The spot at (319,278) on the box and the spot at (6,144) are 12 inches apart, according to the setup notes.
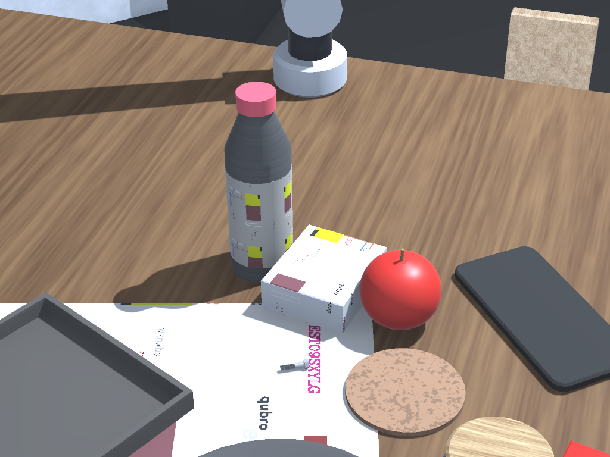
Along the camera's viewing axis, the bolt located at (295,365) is 27.1 inches out.
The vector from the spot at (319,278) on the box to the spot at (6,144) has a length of 12 inches.
